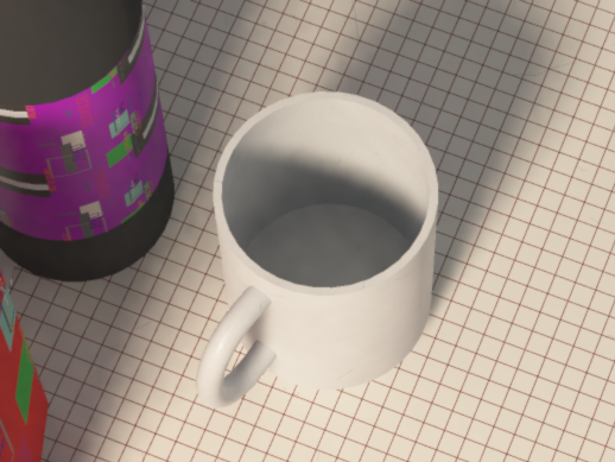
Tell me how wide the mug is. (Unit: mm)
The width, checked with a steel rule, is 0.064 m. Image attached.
64 mm
